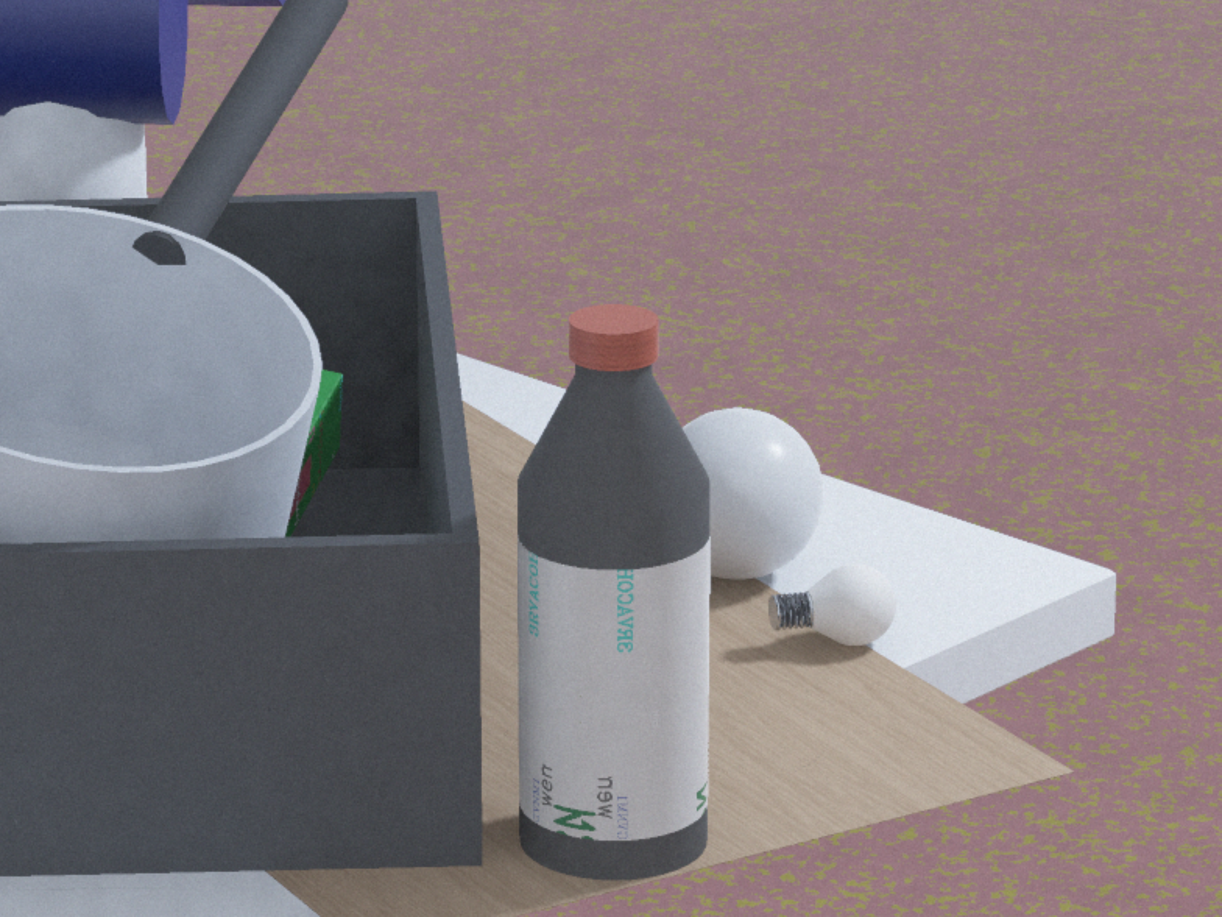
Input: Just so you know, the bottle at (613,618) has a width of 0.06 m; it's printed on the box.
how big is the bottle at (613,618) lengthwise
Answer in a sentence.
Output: Along its longest axis, the bottle at (613,618) measures 0.19 m.
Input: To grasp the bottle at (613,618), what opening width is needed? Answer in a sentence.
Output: The bottle at (613,618) has a width of 0.06 m.
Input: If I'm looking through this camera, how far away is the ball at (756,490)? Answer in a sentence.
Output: Relative to the camera, the ball at (756,490) sits at a depth of 1.81 m.
